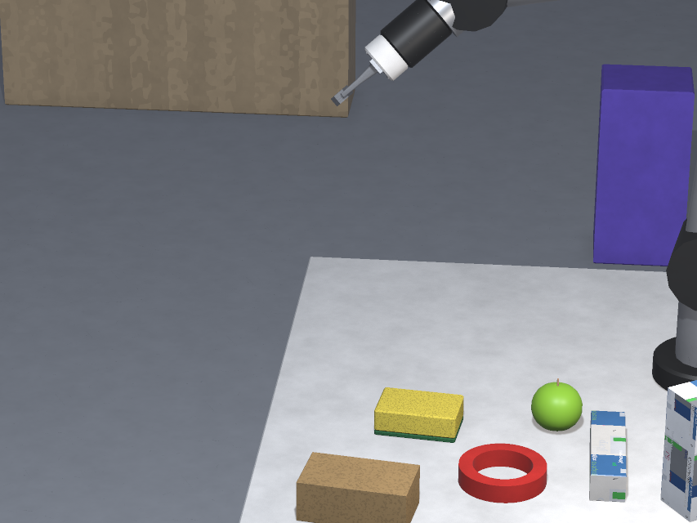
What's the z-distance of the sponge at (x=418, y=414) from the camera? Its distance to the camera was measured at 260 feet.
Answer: It looks closer to 10.3 feet, so I'd double-check that 260 feet.
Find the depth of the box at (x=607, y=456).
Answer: 9.9 feet
